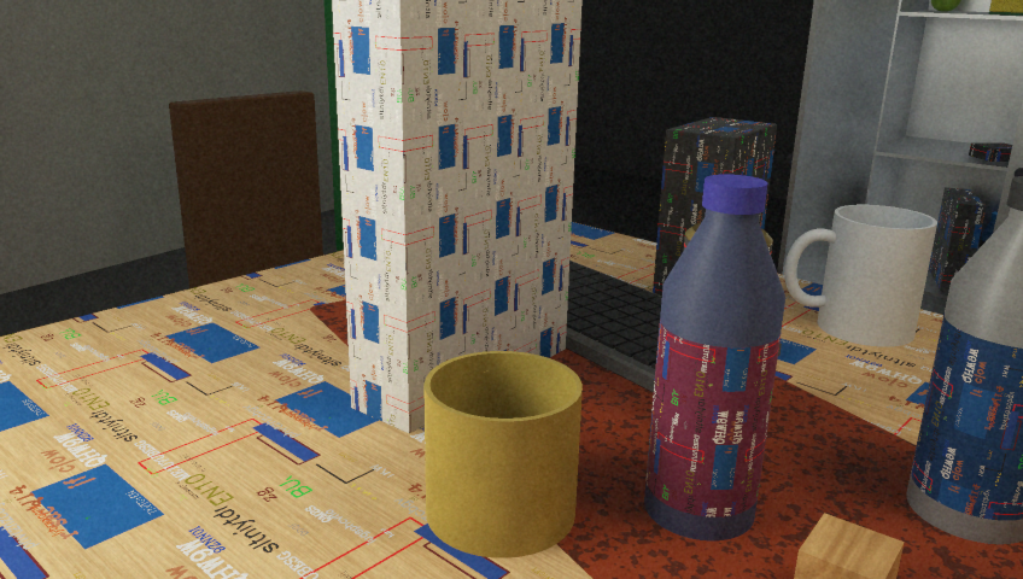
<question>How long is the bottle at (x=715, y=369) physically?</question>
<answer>about 7.5 inches</answer>
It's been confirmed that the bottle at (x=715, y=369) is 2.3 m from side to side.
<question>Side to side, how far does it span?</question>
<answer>That 2.3 m doesn't fit this picture. I'd estimate 2.3 inches.</answer>
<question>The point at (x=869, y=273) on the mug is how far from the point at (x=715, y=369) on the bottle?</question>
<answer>about 13 inches</answer>
